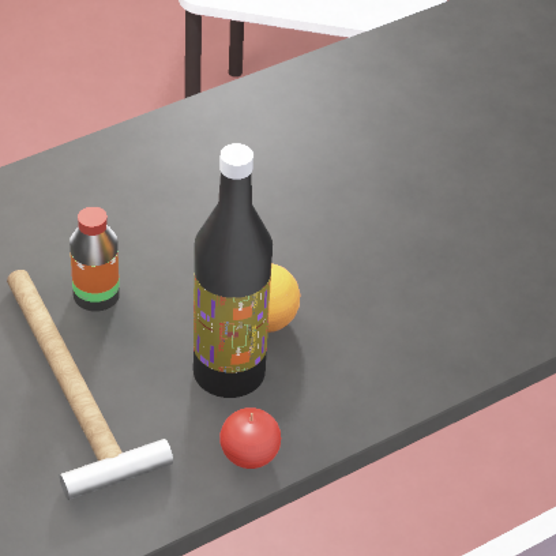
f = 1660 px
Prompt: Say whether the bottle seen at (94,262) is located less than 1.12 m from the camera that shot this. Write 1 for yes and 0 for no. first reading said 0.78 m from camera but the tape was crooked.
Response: 0

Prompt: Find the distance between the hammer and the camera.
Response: 1.67 m, roughly.

